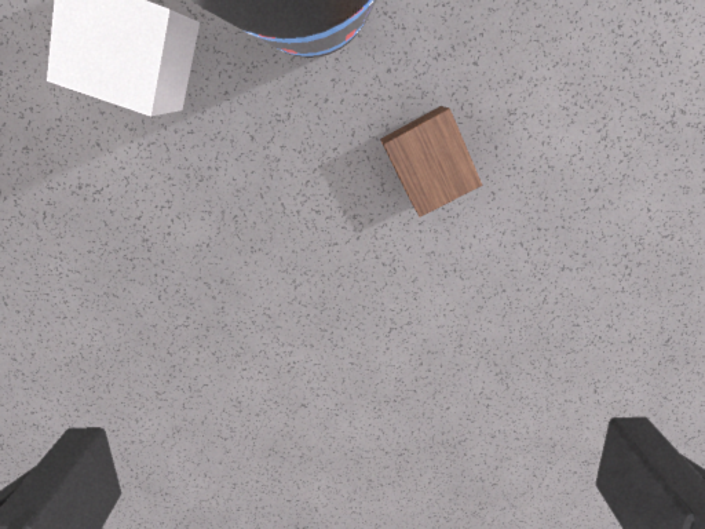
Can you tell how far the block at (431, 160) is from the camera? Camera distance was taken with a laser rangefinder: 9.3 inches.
9.3 inches.
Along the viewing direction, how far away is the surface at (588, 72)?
About 9.6 inches.
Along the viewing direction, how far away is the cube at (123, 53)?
About 7.6 inches.
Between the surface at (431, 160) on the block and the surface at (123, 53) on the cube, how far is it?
About 5.9 inches.
